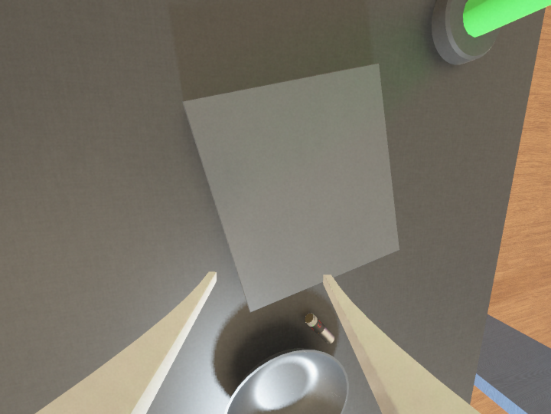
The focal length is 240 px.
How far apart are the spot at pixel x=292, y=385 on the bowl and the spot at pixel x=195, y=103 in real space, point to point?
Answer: about 360 mm
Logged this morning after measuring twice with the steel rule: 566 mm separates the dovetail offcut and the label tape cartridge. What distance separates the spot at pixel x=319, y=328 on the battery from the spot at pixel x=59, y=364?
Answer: about 279 mm
